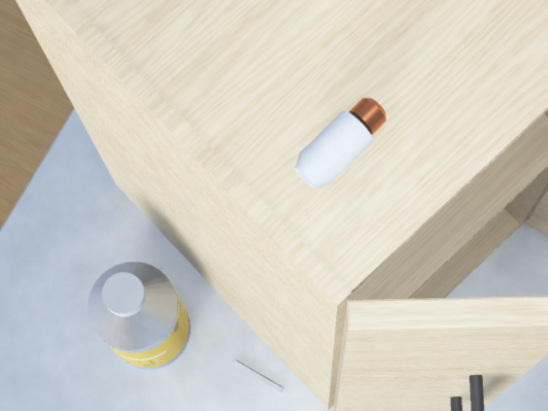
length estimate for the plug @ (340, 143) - 5 centimetres
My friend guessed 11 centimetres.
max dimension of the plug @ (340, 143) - 5 centimetres
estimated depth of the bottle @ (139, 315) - 99 centimetres
